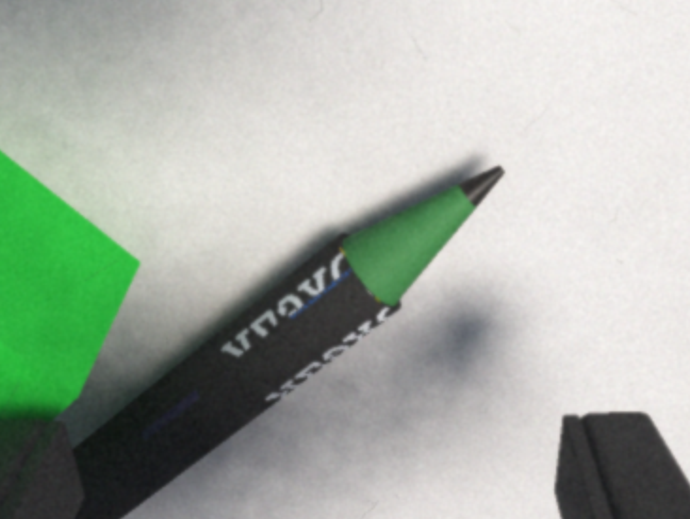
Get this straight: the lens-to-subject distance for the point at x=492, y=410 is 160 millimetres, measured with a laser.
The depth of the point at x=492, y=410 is 160 millimetres.
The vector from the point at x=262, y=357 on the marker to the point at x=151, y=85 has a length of 47 millimetres.
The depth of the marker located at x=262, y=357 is 135 millimetres.
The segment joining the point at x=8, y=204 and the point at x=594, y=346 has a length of 105 millimetres.
